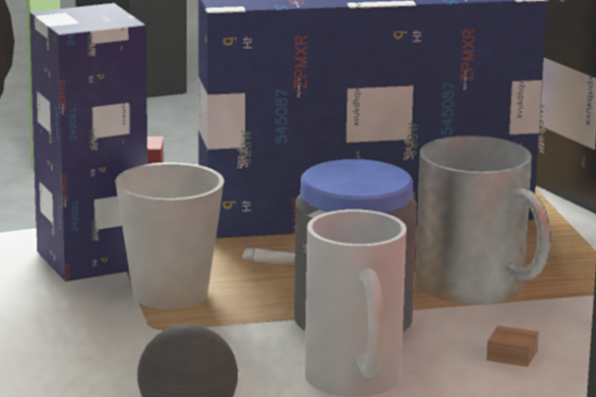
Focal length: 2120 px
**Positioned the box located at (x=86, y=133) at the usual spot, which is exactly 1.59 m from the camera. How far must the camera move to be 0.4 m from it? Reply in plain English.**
It works out to 1.19 m.

